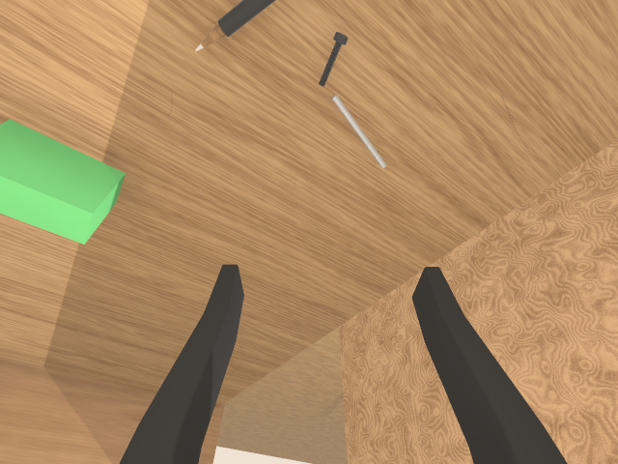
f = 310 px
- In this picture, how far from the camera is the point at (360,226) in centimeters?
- 26.8 centimetres
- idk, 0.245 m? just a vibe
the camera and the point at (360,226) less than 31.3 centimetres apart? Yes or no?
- yes
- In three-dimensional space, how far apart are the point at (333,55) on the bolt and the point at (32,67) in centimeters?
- 17.8 centimetres
